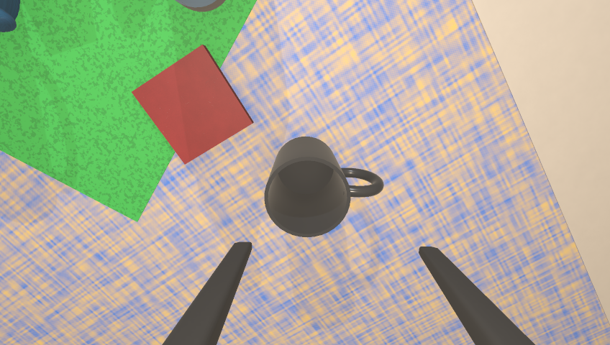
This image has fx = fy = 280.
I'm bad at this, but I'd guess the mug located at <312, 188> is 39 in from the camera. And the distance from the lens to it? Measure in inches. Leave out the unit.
12.2

